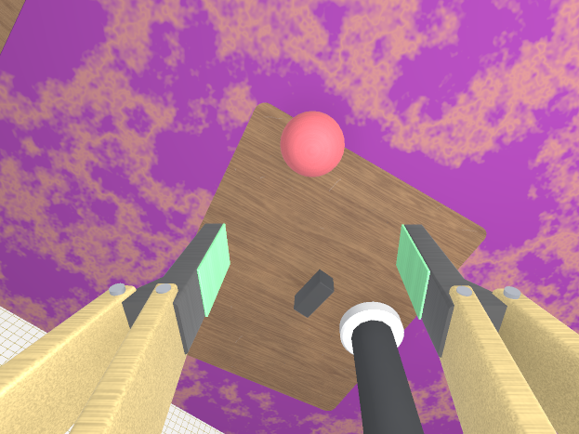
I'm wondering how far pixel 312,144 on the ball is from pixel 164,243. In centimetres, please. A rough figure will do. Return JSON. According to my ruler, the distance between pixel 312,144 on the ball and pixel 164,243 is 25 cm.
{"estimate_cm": 25}
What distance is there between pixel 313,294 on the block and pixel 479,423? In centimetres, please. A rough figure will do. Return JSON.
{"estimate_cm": 34}
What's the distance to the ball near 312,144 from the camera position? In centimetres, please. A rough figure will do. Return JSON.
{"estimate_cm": 30}
